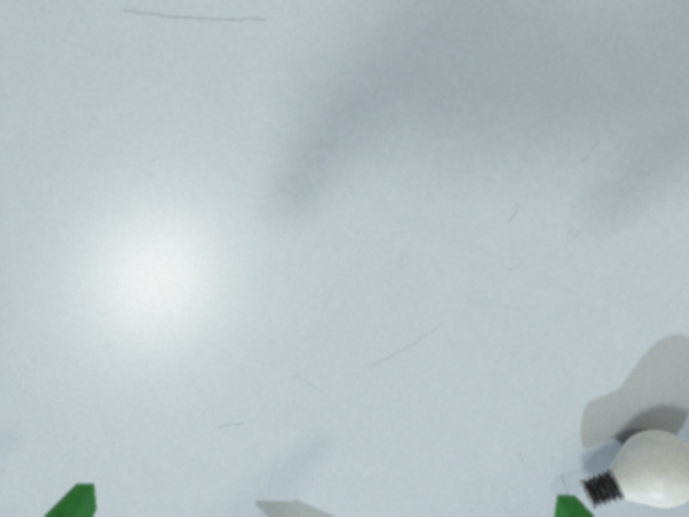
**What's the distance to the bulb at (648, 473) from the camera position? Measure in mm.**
234 mm

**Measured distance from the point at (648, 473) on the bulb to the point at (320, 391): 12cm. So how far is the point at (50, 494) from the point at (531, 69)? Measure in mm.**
247 mm

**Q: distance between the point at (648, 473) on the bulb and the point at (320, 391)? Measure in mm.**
120 mm

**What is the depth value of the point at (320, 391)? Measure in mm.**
249 mm

